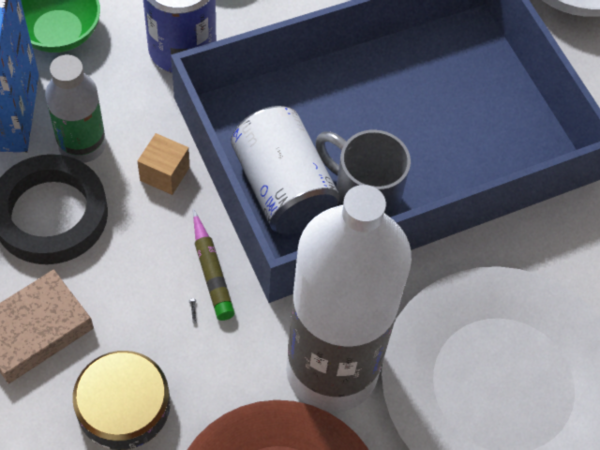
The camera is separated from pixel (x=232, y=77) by 123cm.
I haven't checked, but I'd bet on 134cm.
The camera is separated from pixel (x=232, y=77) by 123cm.
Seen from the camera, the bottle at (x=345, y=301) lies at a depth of 87cm.
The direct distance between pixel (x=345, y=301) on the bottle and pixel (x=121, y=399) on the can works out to 27cm.
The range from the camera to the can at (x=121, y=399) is 103cm.
